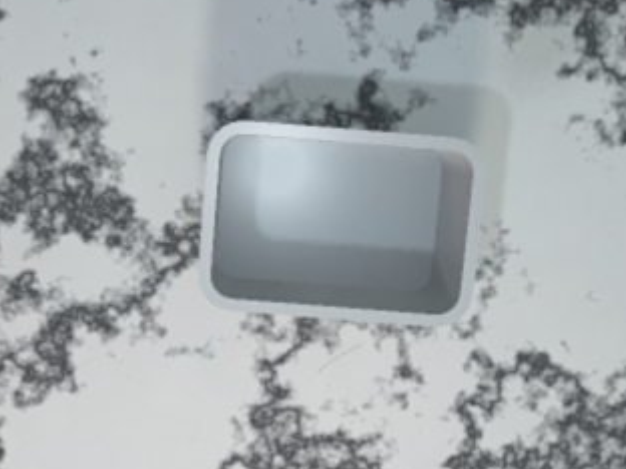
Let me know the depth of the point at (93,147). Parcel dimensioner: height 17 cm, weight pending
45.8 cm
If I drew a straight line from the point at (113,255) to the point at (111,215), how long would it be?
2 cm
